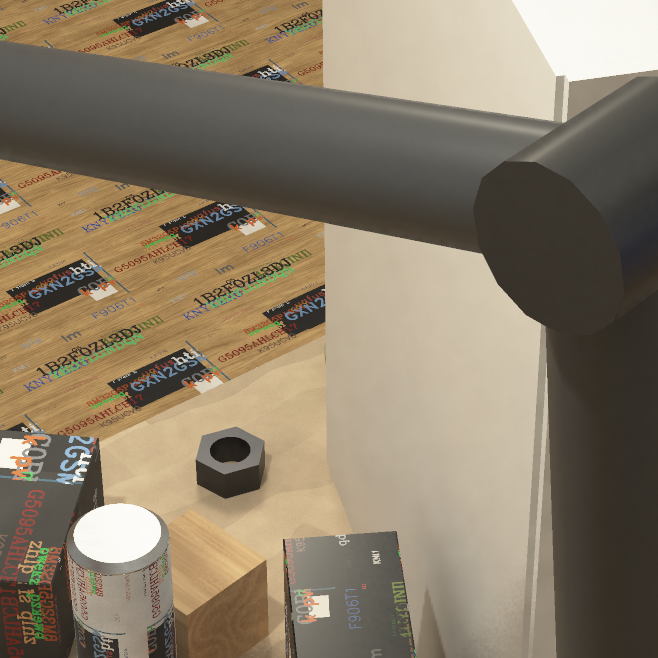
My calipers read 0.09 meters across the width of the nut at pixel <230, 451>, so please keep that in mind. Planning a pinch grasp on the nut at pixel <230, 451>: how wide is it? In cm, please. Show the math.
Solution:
True size = 9.0 cm (your figure)
Answer: 9.0 cm
